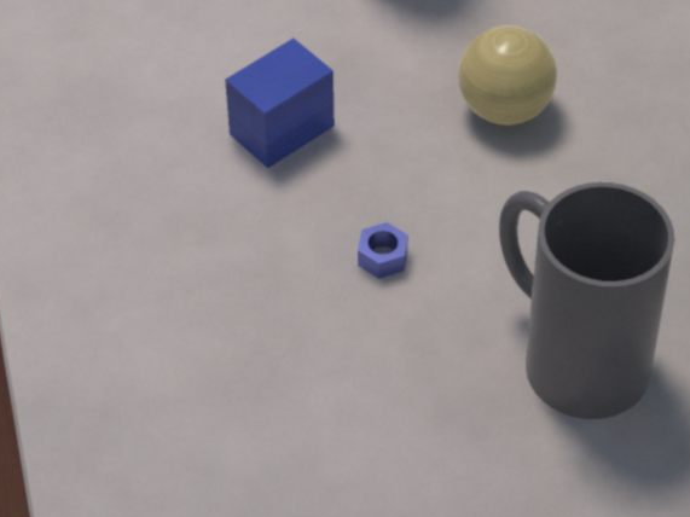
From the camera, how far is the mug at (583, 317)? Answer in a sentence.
The mug at (583, 317) sits 98.9 cm from the camera.
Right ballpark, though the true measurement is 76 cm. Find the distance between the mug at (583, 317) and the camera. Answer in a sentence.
The mug at (583, 317) sits 76 cm from the camera.
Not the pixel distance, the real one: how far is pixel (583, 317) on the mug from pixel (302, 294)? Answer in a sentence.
As the crow flies, pixel (583, 317) on the mug to pixel (302, 294) is 14 cm.
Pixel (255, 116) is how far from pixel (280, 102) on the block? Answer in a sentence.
The Euclidean distance from pixel (280, 102) on the block to pixel (255, 116) measures 1.3 cm.
